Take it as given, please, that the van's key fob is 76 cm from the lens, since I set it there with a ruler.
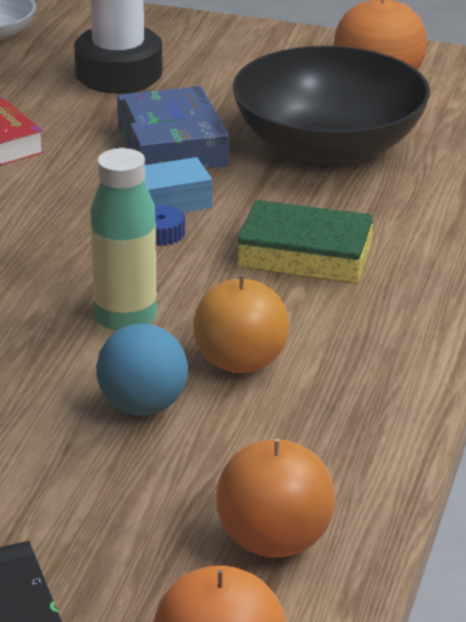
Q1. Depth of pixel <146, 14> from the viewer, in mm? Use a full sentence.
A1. The depth of pixel <146, 14> is 1574 mm.

